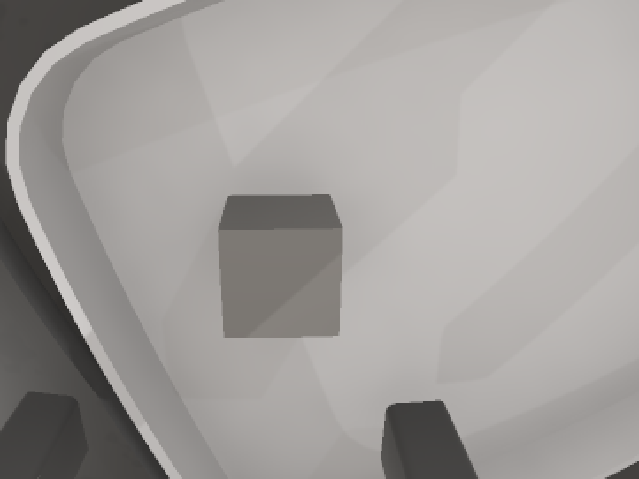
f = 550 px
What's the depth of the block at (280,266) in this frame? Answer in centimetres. 8.6 centimeters.
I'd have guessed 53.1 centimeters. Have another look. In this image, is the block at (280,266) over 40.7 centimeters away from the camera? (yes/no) No.
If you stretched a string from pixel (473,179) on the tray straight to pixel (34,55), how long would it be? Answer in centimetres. 8.8 centimeters.
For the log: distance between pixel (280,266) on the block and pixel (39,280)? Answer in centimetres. 5.6 centimeters.
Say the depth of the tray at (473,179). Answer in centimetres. 10.4 centimeters.
